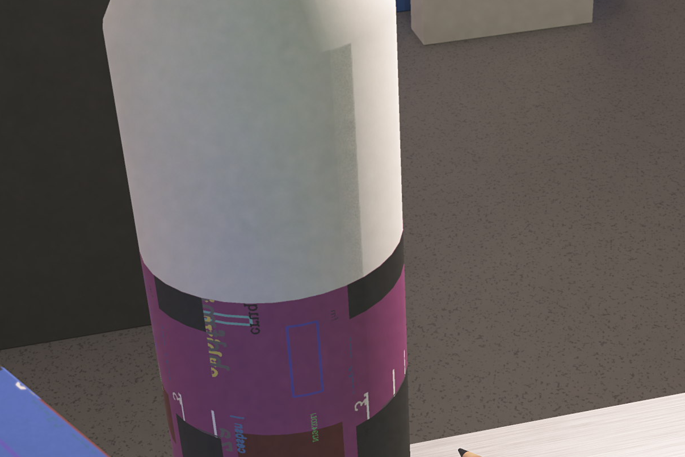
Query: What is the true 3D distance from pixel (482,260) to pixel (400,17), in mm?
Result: 1082
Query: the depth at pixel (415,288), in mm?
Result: 1789
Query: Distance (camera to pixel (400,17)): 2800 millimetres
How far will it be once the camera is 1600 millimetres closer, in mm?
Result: 1200
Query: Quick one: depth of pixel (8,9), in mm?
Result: 1476
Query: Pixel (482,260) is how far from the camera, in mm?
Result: 1862
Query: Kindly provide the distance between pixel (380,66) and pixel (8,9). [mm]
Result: 1234
